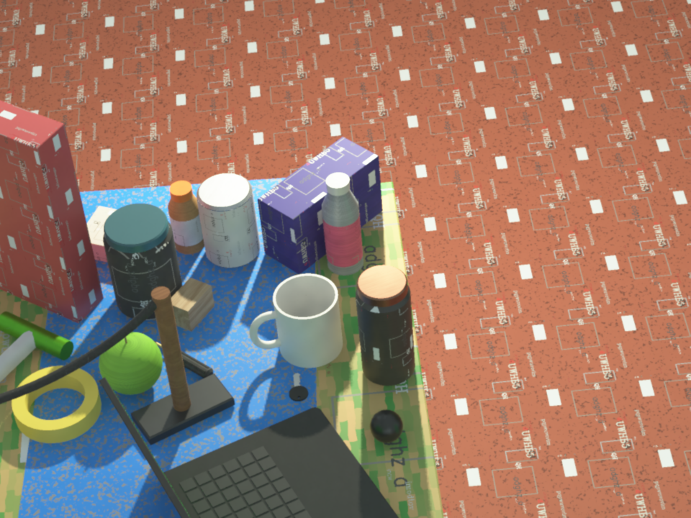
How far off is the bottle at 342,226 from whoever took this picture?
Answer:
2.33 meters
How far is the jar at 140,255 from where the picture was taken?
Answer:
2.28 meters
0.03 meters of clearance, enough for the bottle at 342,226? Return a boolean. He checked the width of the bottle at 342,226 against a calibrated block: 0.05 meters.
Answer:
false
